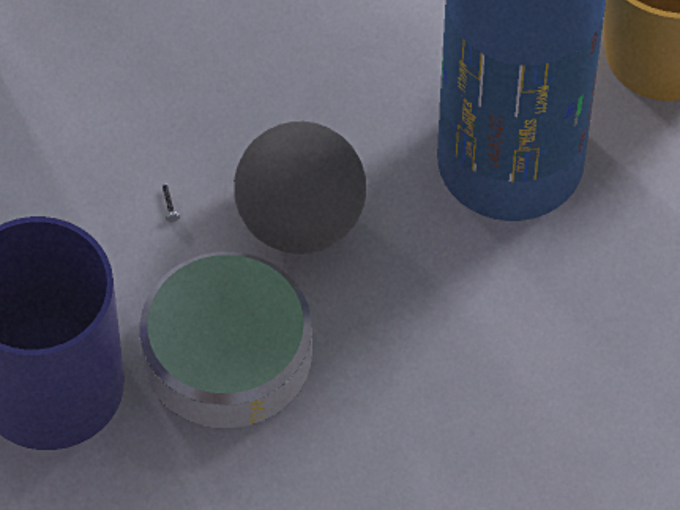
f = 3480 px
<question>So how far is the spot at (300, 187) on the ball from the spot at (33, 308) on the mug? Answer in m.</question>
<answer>0.15m</answer>
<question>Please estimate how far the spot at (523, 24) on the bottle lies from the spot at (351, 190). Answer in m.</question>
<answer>0.16m</answer>
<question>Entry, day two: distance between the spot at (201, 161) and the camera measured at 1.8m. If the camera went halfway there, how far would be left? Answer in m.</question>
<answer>0.9m</answer>
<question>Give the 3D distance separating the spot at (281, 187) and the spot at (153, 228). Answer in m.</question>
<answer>0.09m</answer>
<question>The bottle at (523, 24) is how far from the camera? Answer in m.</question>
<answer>1.62m</answer>
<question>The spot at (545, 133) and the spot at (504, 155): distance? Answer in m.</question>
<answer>0.03m</answer>
